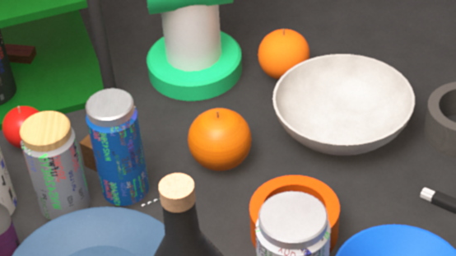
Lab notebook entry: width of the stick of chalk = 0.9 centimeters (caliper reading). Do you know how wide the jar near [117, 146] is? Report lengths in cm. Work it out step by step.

Distance ≈ 107.7 cm
Edges: (93, 151), (141, 143)
Size in the image = √((141 - 93)² + (151 - 143)²) = 49 px
Focal length ≈ 870 px
Physical size = distance × size in the image / focal length = 107.7 × 49 / 870 = 6.1 cm
